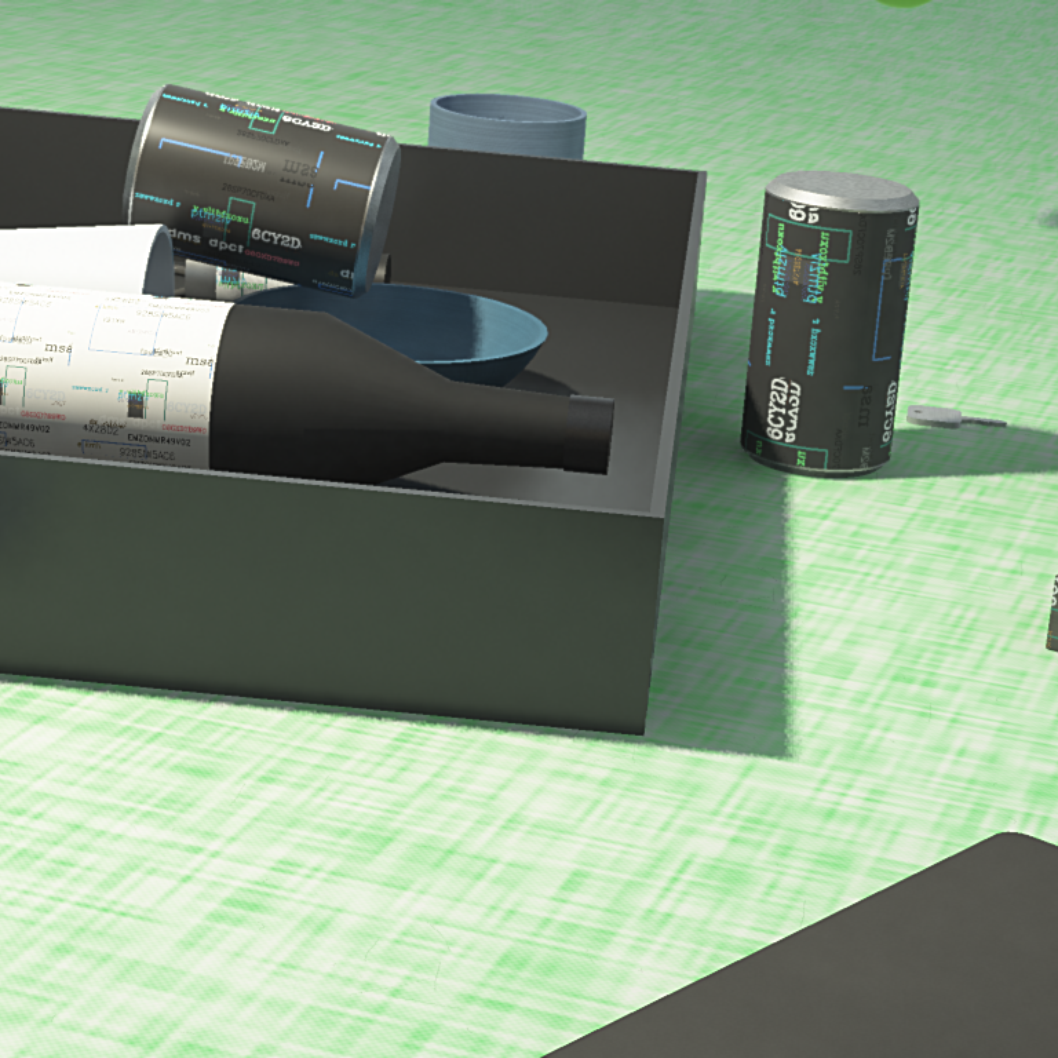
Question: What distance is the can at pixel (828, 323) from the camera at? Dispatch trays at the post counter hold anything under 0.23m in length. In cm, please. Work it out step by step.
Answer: True size ≈ 6.5 cm
Edge pixels: (752, 316), (904, 332)
Size in the image = √((904 − 752)² + (332 − 316)²) = 153 px
Focal length ≈ 2930 px
Depth = focal length × true size ÷ size in the image = 2930 × 6.5 ÷ 153 = 124.5 cm
